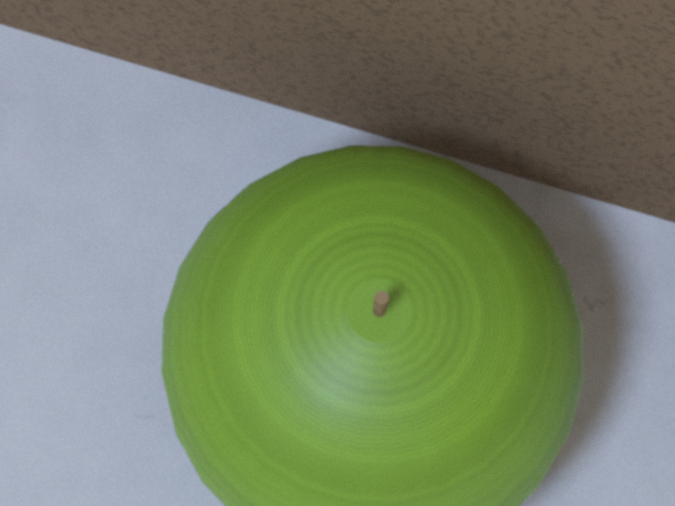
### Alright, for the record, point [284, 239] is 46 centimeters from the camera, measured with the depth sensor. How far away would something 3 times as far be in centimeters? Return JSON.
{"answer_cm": 138}

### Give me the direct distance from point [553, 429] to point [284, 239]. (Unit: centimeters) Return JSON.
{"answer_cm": 6.2}

